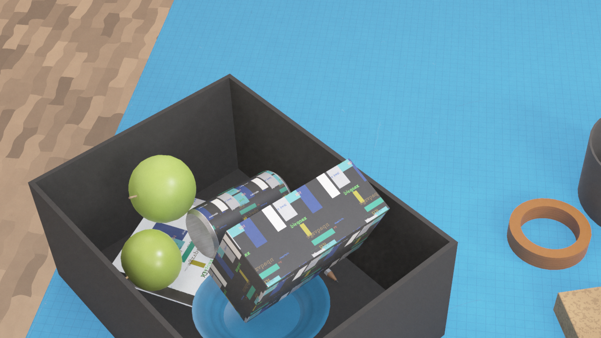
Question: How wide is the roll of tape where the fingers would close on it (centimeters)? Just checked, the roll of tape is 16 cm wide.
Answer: 16 cm

